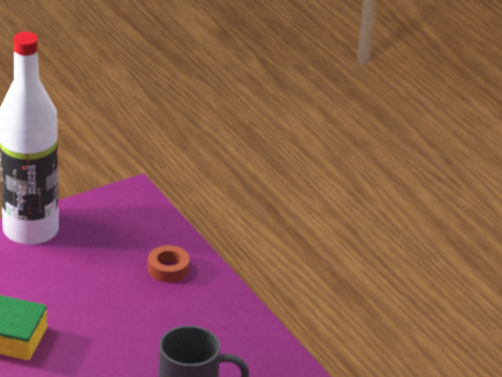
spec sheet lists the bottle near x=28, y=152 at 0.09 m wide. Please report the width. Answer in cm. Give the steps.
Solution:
Actual size ≈ 9.0 cm (as stated)
There's nothing to calculate: the width is 9.0 cm.
